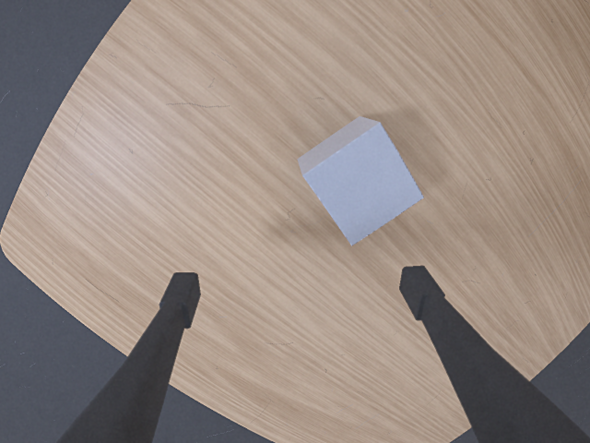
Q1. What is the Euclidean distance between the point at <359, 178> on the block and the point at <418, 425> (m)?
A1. around 0.241 m

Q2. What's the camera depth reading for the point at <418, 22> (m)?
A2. around 0.162 m

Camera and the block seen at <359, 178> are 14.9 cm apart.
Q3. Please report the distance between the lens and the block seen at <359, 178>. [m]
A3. 0.149 m

